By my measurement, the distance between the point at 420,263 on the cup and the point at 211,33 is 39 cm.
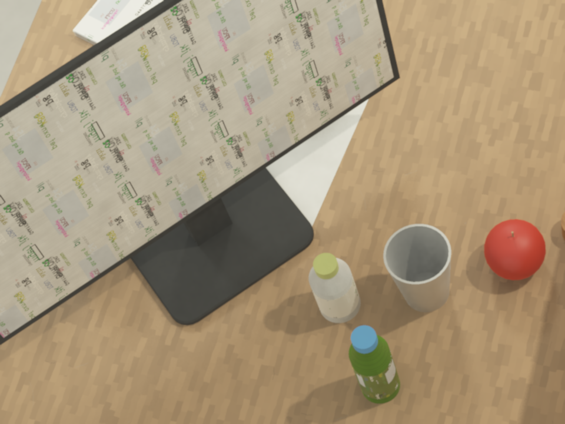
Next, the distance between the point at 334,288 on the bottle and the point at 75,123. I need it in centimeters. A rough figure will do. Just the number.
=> 36
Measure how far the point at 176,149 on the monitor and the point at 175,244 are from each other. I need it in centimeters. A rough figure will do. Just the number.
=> 22
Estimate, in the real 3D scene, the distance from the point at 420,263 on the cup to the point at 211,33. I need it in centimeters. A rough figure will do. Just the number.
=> 39
